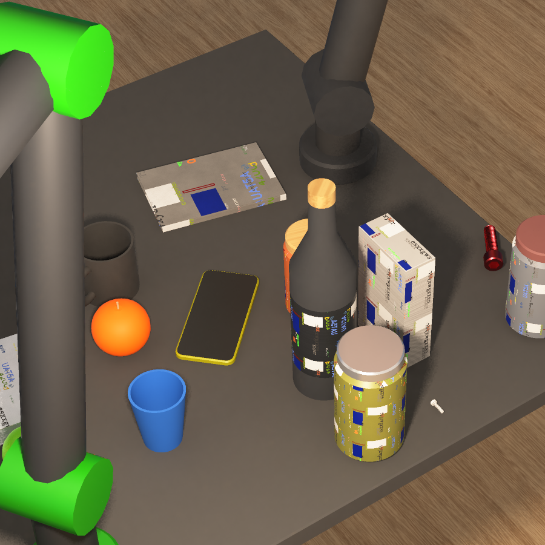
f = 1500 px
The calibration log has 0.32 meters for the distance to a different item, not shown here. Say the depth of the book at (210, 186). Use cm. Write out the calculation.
Physical size ≈ 17.5 cm
Edge pixels: (149, 202), (271, 170)
Apparent size = √((271 - 149)² + (202 - 170)²) = 126 px
Depth = focal length · physical size / apparent size = 1500 · 17.5 / 126 = 208.3 cm
